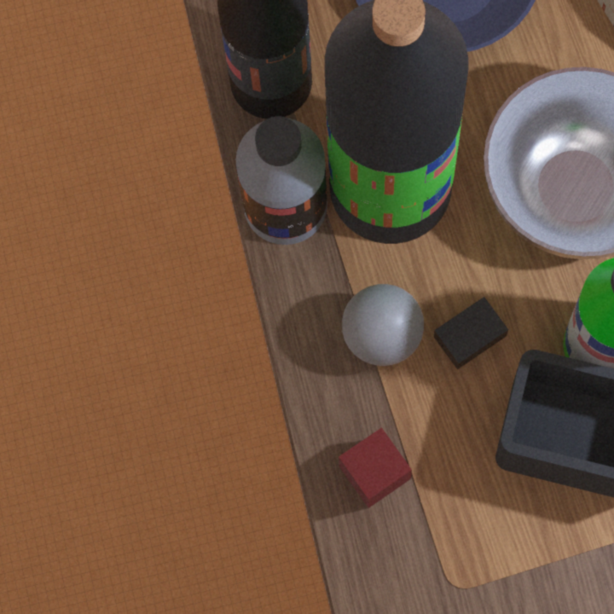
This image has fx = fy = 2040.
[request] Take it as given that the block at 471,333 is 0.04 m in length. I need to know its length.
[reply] The overall length of the block at 471,333 works out to 0.04 m.
